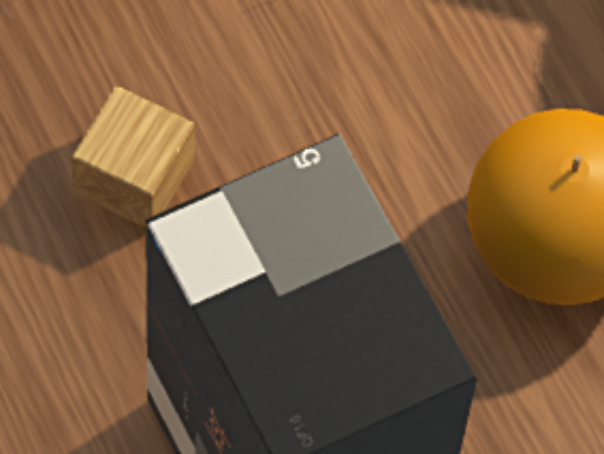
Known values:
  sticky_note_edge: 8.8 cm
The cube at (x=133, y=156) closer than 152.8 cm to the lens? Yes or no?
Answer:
Yes.
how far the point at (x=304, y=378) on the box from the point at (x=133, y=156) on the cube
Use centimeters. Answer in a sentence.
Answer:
The direct distance between the point at (x=304, y=378) on the box and the point at (x=133, y=156) on the cube works out to 20.3 cm.
